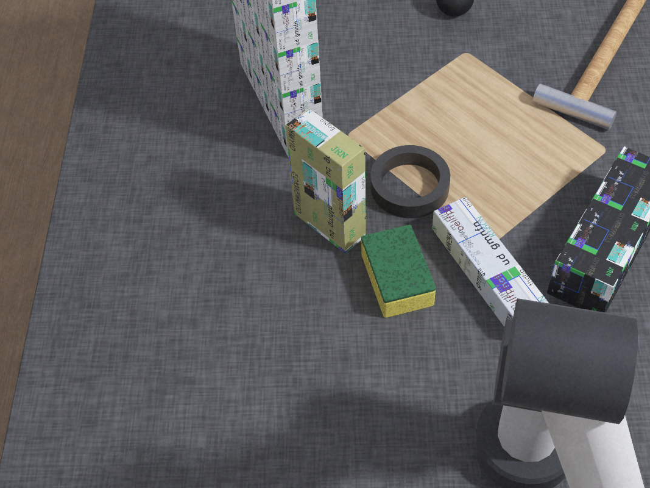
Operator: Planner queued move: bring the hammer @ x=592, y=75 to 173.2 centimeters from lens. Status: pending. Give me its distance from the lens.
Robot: Approximately 136.1 centimeters
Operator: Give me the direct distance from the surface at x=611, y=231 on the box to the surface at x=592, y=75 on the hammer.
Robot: Approximately 30.3 centimeters
